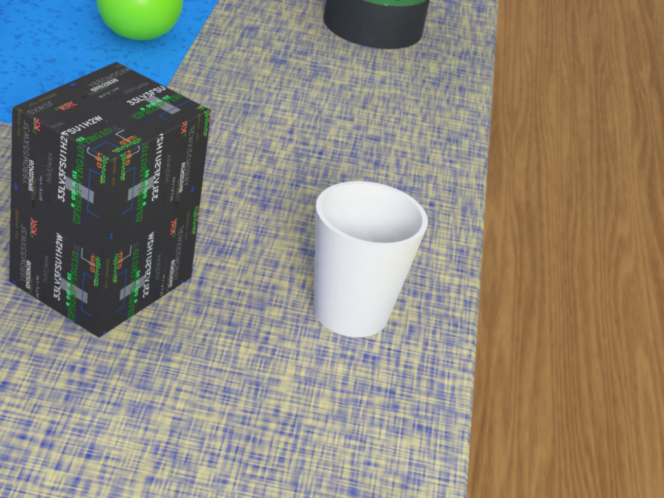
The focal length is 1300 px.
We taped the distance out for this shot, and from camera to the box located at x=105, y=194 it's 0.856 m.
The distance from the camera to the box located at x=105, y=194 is 0.856 m.
